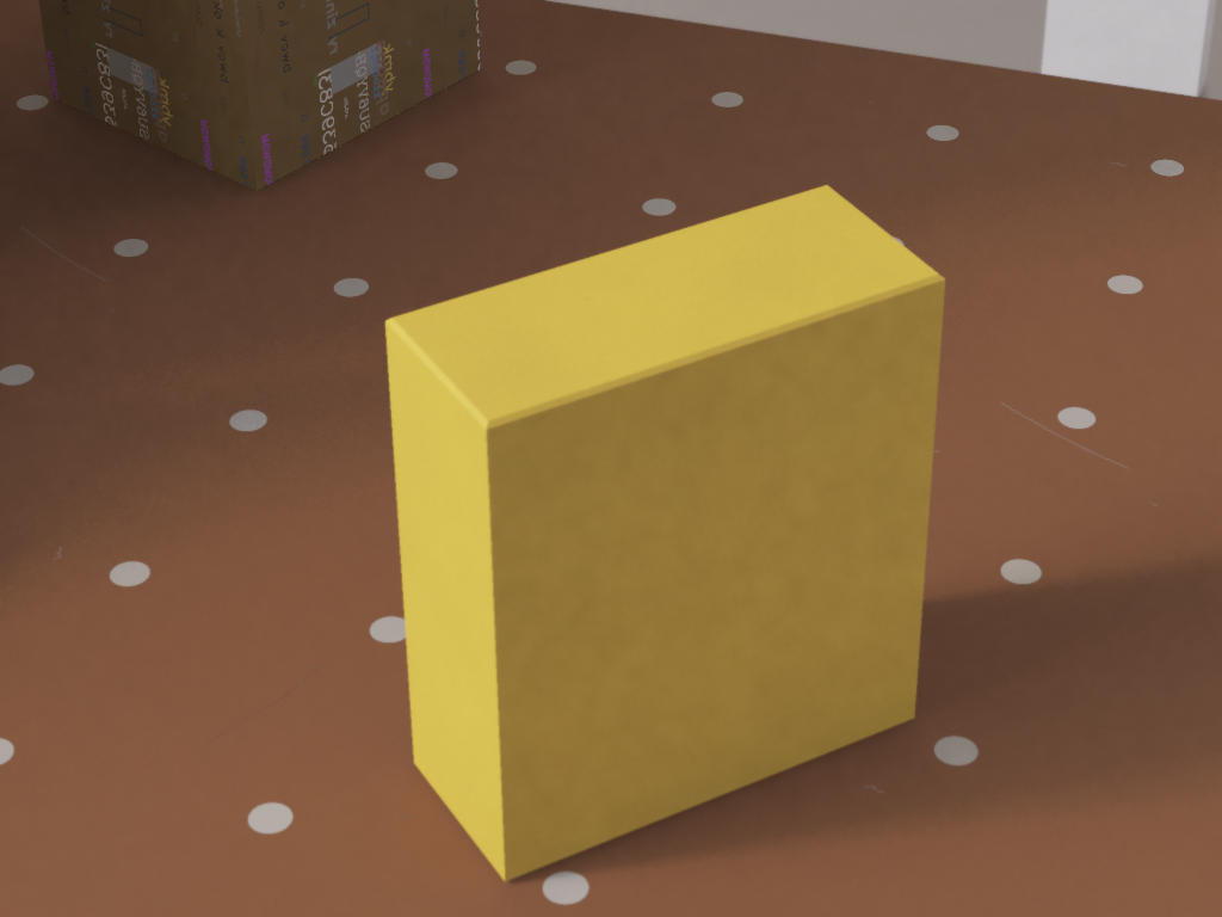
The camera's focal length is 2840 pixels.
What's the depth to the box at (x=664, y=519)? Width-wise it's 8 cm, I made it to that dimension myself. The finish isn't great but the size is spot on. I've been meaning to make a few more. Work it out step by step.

Actual size: about 8.0 cm (as stated)
Edges: (405, 612), (932, 451)
Size in pixels = sqrt((932 - 405)^2 + (612 - 451)^2) = 551 px
Distance = focal length * actual size / size in pixels = 2840 * 8.0 / 551 = 41.2 cm
